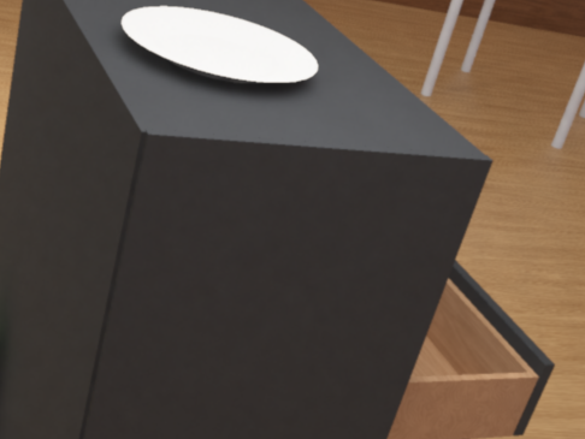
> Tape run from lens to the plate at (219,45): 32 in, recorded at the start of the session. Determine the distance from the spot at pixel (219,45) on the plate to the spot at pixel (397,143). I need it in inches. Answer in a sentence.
Taking depth into account, the spot at pixel (219,45) on the plate and the spot at pixel (397,143) are 7 in apart.
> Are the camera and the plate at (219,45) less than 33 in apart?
yes
